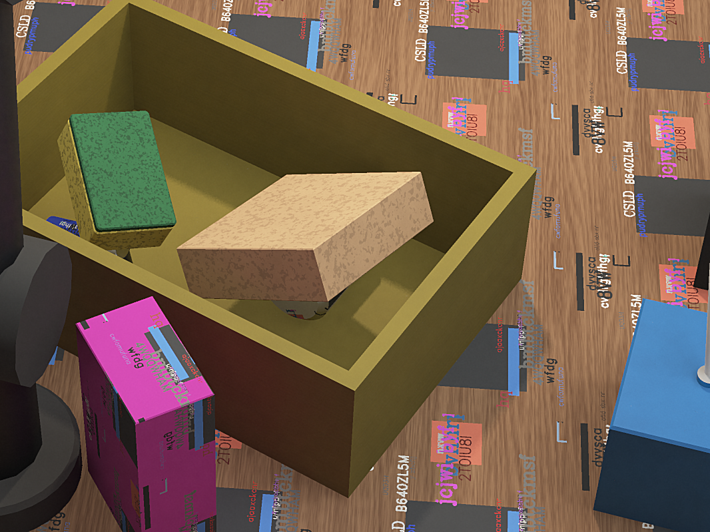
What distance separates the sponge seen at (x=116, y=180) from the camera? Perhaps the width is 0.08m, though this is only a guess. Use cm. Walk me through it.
True size ≈ 7.3 cm
Opposite edges: (69, 191), (163, 169)
Apparent size = √((163 - 69)² + (191 - 169)²) = 97 px
Focal length ≈ 2120 px
Depth = focal length · true size / apparent size = 2120 · 7.3 / 97 = 159.5 cm
